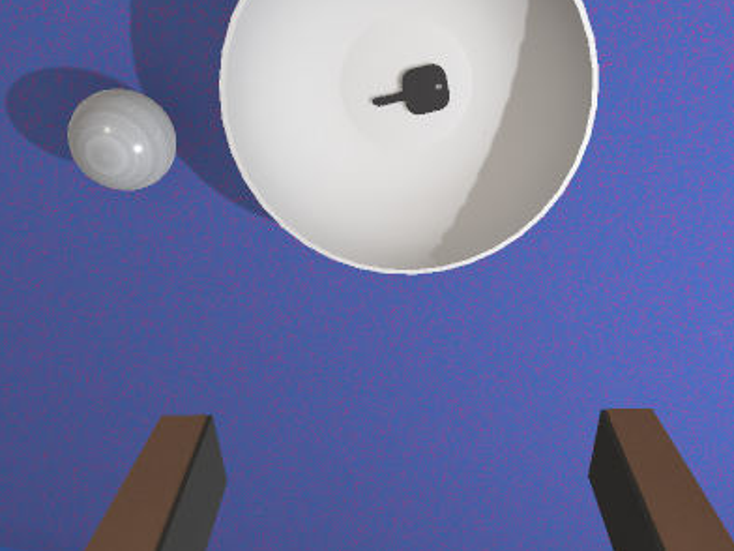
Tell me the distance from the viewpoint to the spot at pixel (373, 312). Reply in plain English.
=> Depth: 45.4 centimeters.
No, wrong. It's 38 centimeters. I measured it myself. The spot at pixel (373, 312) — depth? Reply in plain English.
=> It's 38 centimeters away.
